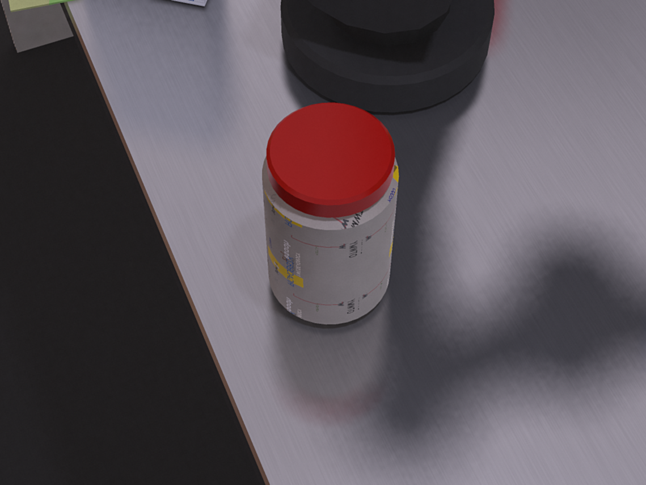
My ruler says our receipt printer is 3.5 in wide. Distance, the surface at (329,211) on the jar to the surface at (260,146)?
7.1 in.
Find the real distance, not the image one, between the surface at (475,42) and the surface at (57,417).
34.2 in.
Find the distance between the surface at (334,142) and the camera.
24.6 in.
